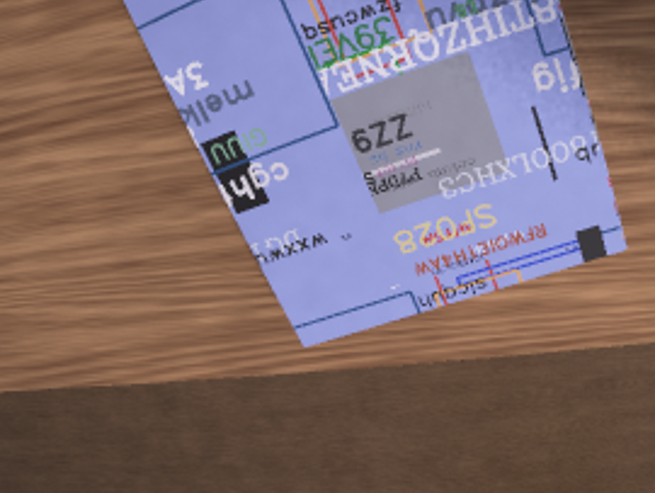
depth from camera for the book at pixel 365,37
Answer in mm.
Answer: about 259 mm
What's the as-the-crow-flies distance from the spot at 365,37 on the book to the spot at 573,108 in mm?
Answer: about 79 mm
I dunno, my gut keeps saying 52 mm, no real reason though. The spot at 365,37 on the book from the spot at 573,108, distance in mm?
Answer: about 79 mm
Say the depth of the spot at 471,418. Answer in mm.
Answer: about 1220 mm
